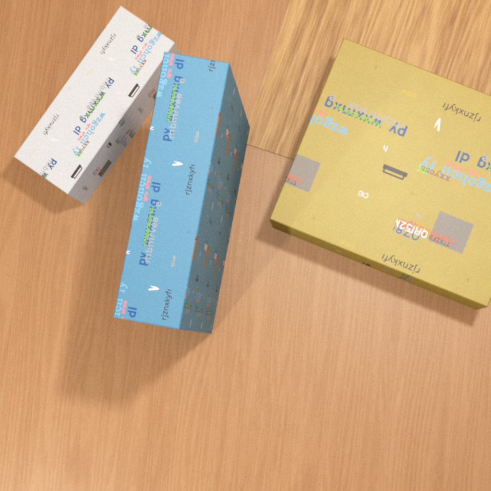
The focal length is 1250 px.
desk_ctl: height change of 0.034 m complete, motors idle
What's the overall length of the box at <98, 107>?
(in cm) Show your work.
Depth ≈ 117.4 cm
Edges: (49, 180), (155, 30)
Size in the image = √((155 - 49)² + (180 - 30)²) = 184 px
Actual size = depth · size in the image / focal length = 117.4 · 184 / 1250 = 17.3 cm
